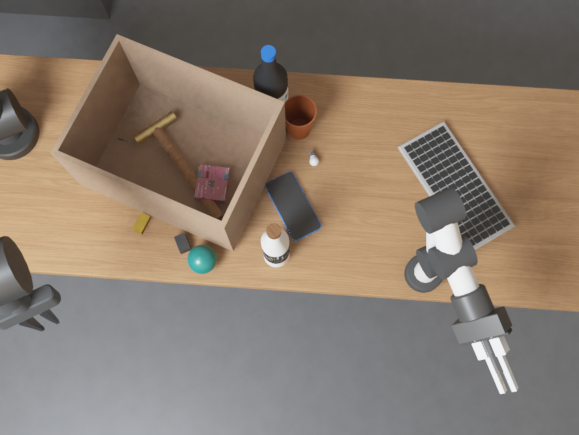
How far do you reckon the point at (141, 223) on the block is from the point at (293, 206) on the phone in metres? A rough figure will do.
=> Approx. 0.4 metres
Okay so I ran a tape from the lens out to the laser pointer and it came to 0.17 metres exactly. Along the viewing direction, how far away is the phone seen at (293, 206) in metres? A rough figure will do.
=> Approx. 1.7 metres
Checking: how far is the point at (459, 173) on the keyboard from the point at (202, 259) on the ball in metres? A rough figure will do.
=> Approx. 0.6 metres
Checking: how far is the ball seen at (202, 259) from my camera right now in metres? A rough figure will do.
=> Approx. 1.6 metres
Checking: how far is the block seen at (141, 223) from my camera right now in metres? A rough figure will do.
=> Approx. 1.6 metres
